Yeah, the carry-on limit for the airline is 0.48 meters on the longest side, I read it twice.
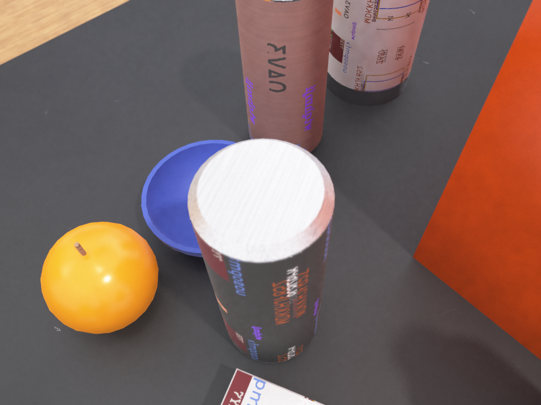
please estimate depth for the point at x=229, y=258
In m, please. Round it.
About 0.17 meters.
